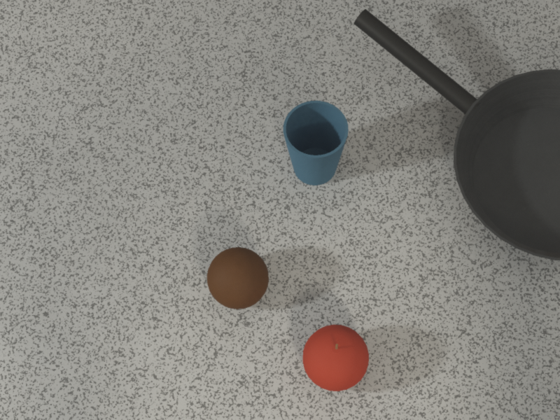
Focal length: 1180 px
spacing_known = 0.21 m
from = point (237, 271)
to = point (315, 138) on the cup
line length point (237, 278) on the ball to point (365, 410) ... 0.2 m
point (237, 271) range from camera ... 1.26 m
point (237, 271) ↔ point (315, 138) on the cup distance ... 0.21 m
